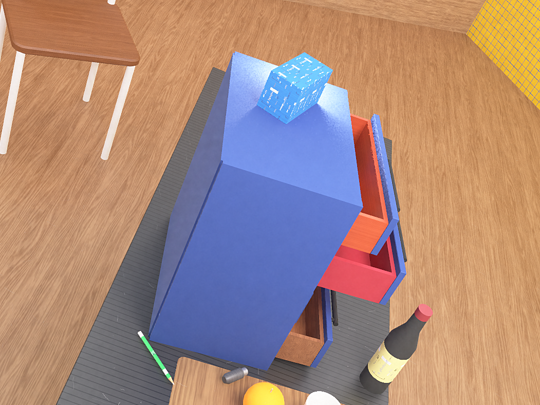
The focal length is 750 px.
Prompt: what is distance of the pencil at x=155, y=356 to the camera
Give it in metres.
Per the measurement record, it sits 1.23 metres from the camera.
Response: 1.23 metres

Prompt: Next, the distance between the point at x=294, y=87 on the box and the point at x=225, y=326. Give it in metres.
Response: 0.41 metres

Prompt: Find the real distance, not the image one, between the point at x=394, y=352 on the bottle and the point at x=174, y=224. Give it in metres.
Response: 0.46 metres

